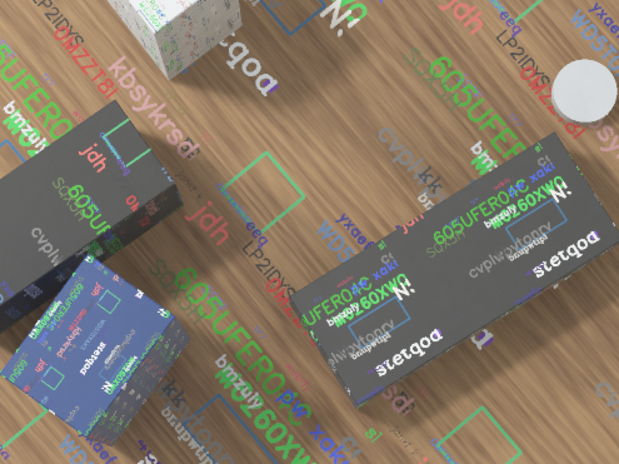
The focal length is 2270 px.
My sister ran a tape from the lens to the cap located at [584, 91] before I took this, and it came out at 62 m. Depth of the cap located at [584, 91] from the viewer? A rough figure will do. It looks closer to 1.5 m, so I'd double-check that 62 m.
